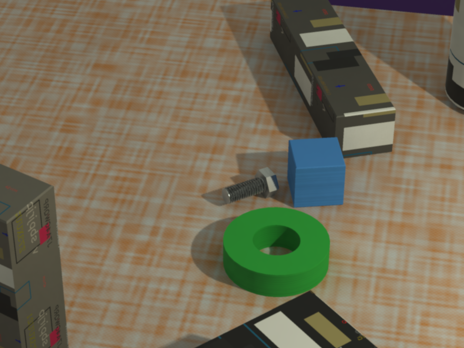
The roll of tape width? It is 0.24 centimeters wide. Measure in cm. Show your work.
0.24 centimeters can't be right, so I'll go by the picture.
Depth: about 87.2 cm
Edge pixels: (223, 252), (329, 252)
Size in pixels = 329 - 223 = 106 px
Focal length: about 1320 px
Actual size = depth * size in pixels / focal length = 87.2 * 106 / 1320 = 7.0 cm
